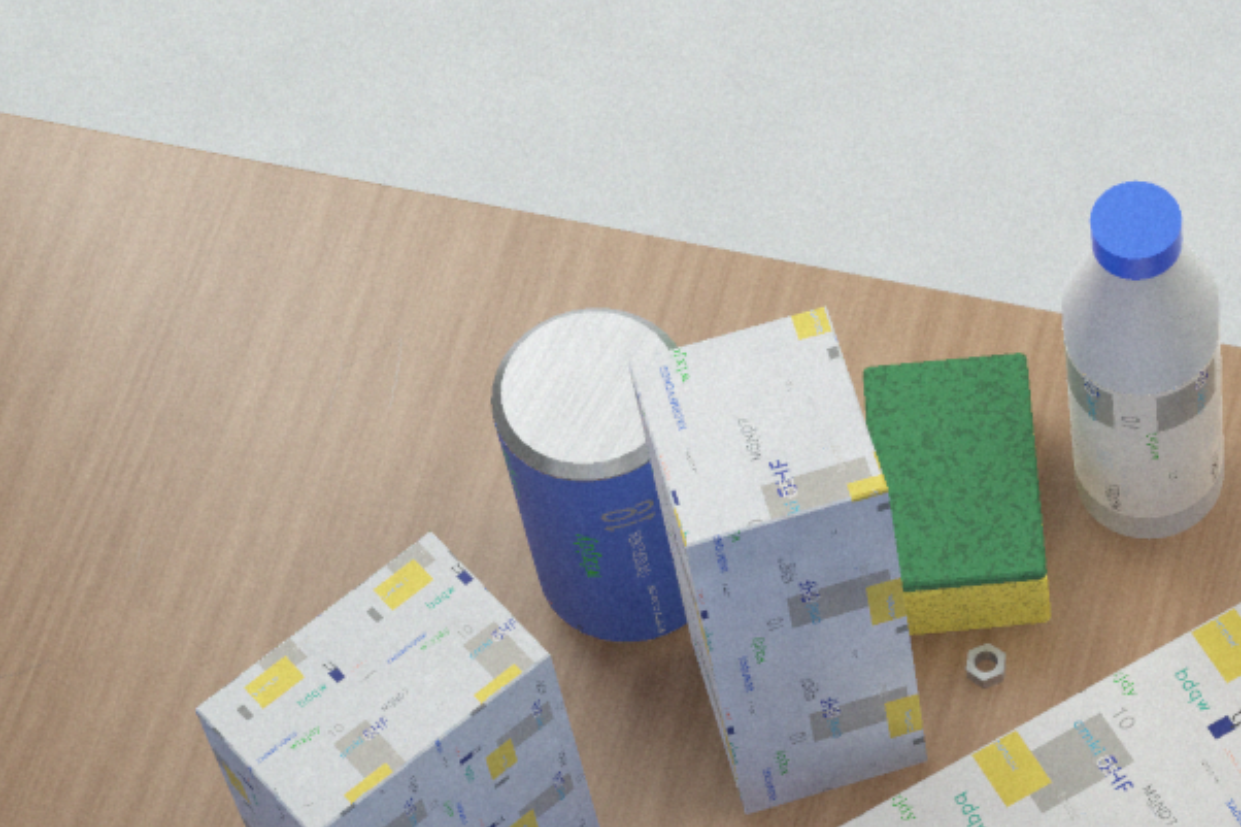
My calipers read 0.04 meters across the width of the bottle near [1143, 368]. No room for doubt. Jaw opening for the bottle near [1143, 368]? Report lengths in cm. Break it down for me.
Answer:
True size ≈ 4.0 cm (from the question)
There's nothing to calculate: the width is 4.0 cm.
